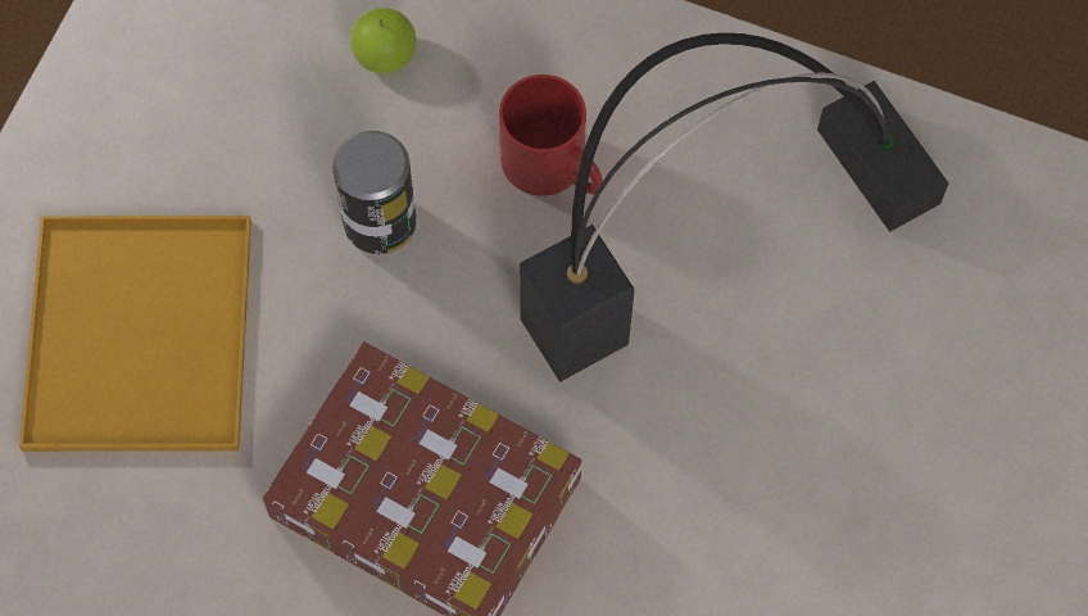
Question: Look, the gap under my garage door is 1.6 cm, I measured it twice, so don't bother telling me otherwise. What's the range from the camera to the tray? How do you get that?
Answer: Real span ≈ 19.0 cm
Edges: (30, 328), (244, 339)
Span in pixels = √((244 - 30)² + (339 - 328)²) = 214 px
Focal length ≈ 2190 px
Depth = focal length × real span / span in pixels = 2190 × 19.0 / 214 = 194.4 cm
